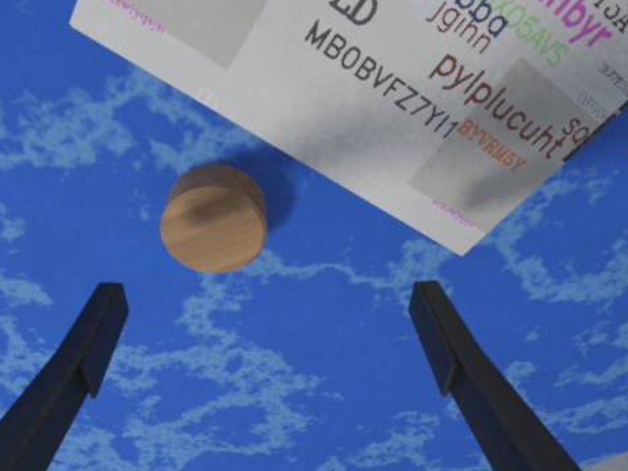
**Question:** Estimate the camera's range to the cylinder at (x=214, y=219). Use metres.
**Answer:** 0.148 m from the camera.

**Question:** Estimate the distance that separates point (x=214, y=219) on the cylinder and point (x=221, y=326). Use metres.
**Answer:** They're about 0.08 m apart.

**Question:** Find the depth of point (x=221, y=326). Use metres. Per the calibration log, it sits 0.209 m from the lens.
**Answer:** Depth: 0.209 m.

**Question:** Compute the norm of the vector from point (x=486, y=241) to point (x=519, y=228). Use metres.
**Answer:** 0.014 m

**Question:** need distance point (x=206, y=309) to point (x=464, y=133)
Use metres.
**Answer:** It comes to 0.136 m.

